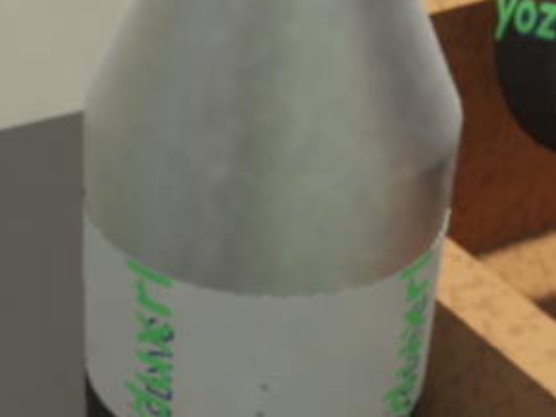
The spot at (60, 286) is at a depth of 396 millimeters.
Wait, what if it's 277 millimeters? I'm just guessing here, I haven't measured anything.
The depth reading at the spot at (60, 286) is 396 millimeters.
